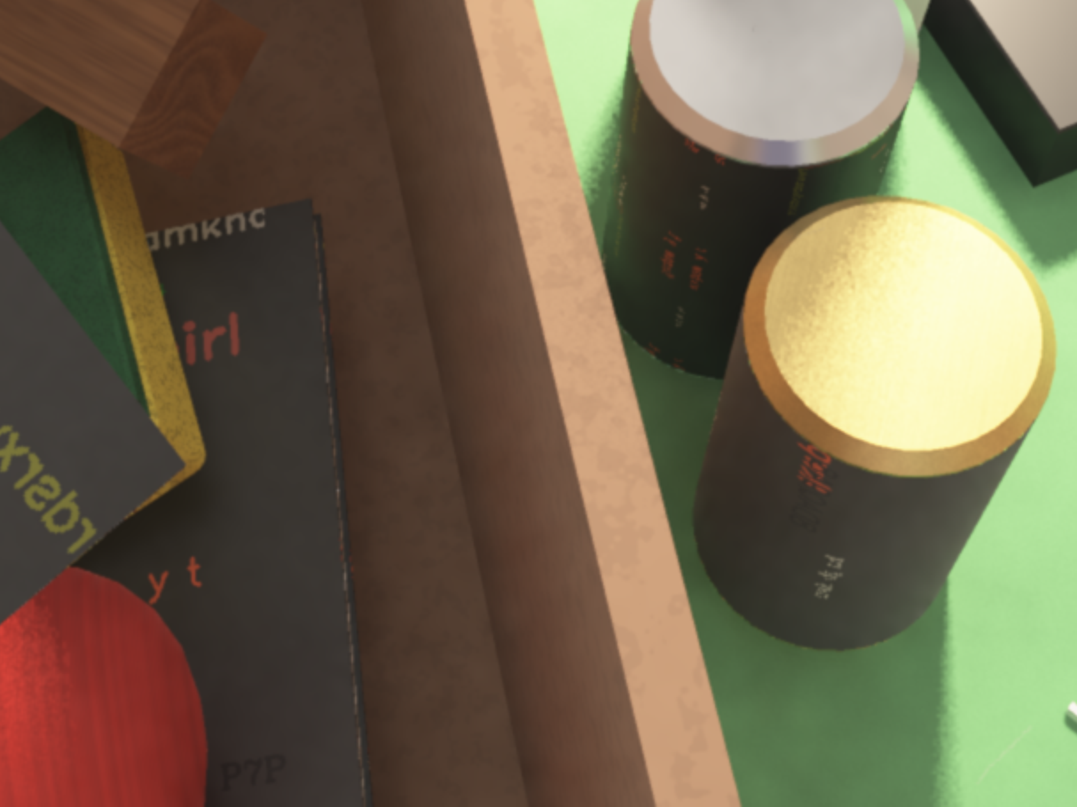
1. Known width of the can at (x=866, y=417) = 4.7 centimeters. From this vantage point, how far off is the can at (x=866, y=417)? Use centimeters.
33.6 cm.
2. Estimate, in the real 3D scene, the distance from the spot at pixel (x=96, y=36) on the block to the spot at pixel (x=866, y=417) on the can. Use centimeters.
15 cm.
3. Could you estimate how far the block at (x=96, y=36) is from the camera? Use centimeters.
39.3 cm.
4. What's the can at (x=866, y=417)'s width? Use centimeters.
4.7 cm.
